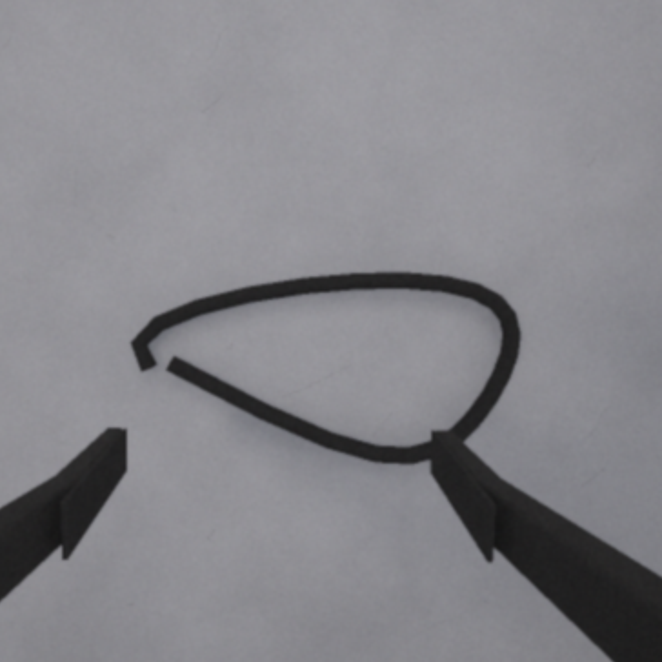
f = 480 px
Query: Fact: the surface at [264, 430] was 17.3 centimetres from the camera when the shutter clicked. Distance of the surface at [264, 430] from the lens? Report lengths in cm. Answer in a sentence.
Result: It's 17.3 centimetres.
